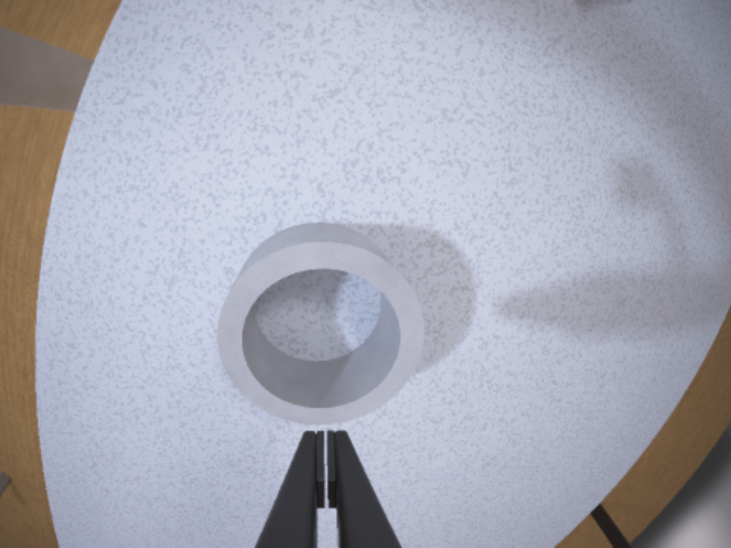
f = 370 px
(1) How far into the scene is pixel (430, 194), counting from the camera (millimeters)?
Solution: 206 mm.
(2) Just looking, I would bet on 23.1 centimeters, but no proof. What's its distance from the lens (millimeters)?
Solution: 206 mm.
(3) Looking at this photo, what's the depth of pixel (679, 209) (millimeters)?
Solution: 244 mm.
